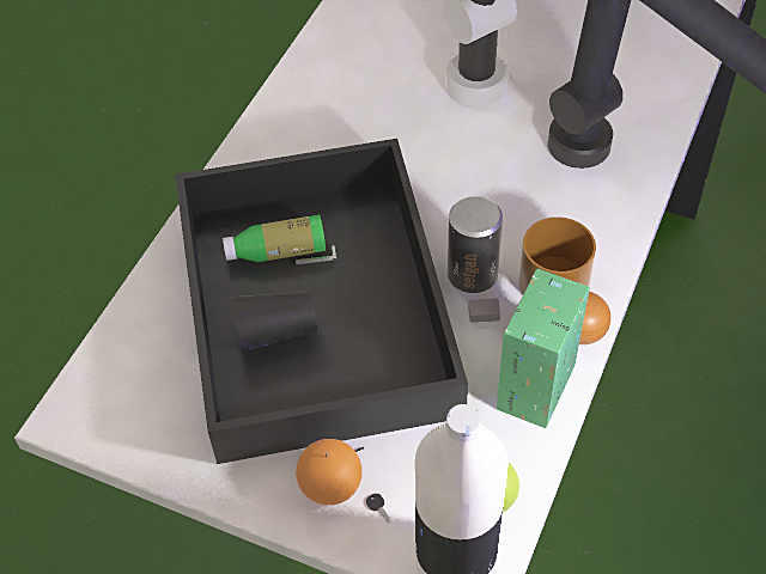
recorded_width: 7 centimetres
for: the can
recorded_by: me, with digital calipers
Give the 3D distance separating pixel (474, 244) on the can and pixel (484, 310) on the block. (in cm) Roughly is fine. It comes to 11 centimetres.
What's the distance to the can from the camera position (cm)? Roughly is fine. The depth is 160 centimetres.
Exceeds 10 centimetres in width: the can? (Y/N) N
